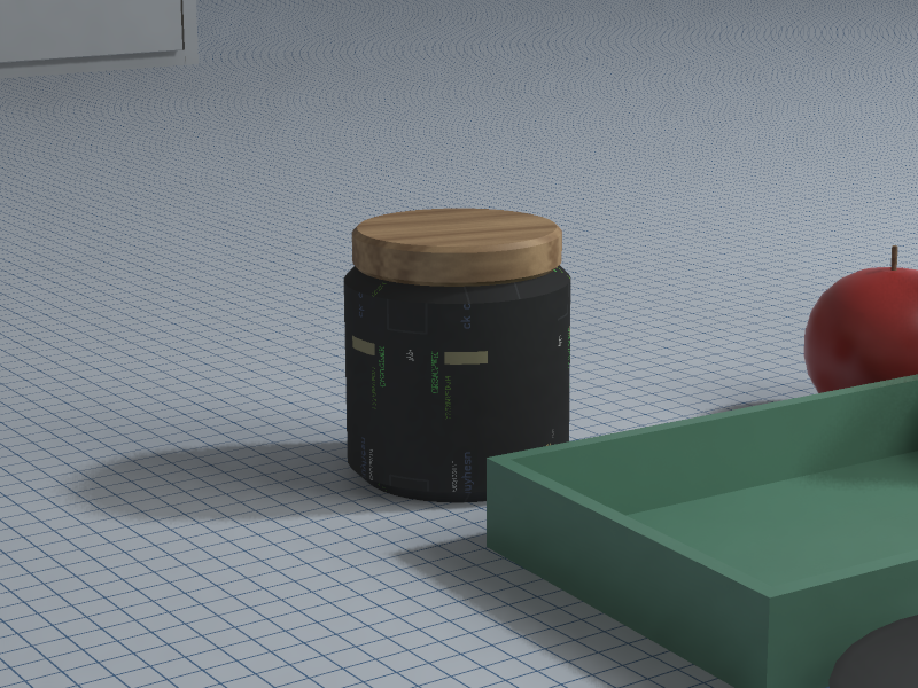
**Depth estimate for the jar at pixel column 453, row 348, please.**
Approximately 691 millimeters

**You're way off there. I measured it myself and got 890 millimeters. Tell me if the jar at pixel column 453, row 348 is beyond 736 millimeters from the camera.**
Yes

